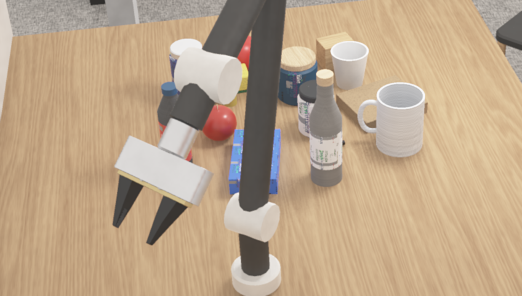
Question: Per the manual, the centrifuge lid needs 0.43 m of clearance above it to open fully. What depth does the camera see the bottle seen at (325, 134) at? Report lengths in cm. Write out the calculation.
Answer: Actual size ≈ 5.8 cm
Endpoints: (309, 128), (341, 128)
Size in pixels = 341 − 309 = 32 px
Focal length ≈ 1050 px
Distance from the camera = focal length × actual size ÷ size in pixels = 1050 × 5.8 ÷ 32 = 190.3 cm
